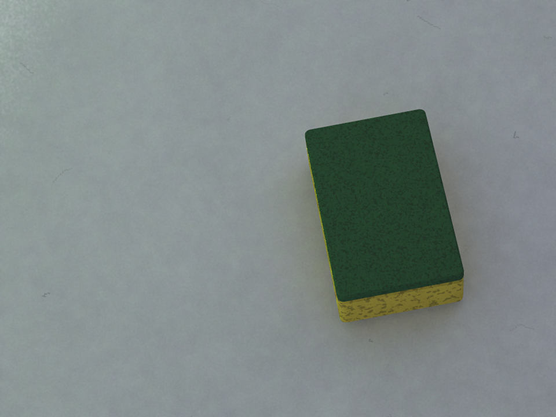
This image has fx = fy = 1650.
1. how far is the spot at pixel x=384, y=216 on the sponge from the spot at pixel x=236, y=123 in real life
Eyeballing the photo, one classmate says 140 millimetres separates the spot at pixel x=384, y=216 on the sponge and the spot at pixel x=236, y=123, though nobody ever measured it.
roughly 118 millimetres
